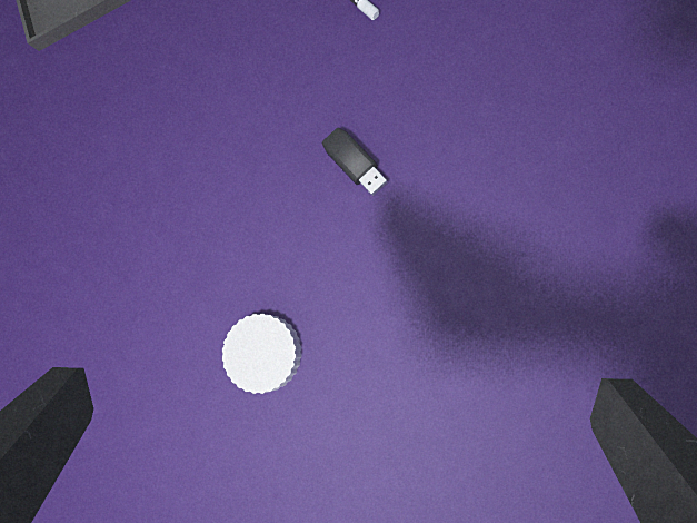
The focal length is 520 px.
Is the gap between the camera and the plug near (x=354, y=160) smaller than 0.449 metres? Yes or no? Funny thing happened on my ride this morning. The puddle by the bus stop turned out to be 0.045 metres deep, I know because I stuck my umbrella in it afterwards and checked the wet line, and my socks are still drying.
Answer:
Yes
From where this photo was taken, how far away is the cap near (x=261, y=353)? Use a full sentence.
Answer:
In camera coordinates, the cap near (x=261, y=353) has a depth of 0.3 metres.
